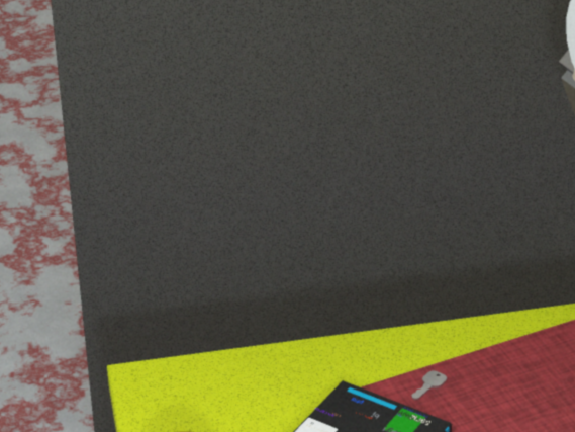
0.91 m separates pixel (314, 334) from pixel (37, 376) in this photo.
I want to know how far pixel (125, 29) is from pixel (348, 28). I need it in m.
About 0.19 m.
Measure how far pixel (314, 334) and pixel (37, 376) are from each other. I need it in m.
0.91 m.
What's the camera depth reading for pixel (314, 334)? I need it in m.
About 1.75 m.
